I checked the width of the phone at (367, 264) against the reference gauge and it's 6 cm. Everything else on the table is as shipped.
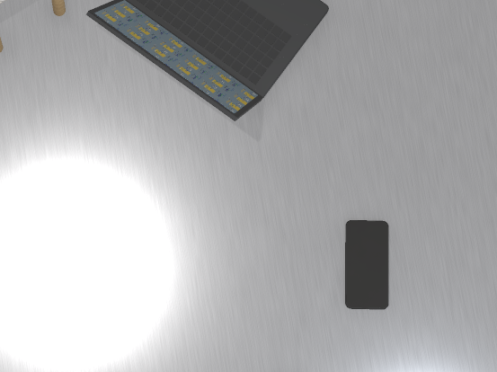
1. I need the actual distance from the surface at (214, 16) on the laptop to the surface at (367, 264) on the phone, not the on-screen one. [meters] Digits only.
0.41
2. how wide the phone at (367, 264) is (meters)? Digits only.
0.06
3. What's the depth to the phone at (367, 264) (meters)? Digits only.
2.49
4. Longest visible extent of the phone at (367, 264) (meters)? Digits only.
0.12
